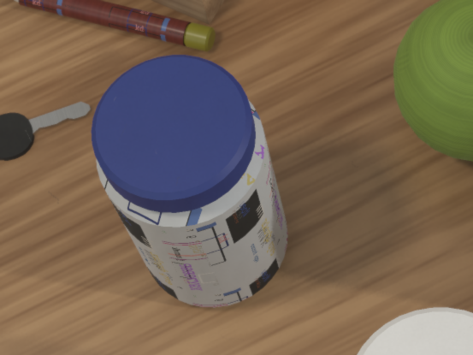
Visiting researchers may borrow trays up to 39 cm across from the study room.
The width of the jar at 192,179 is 6 cm.
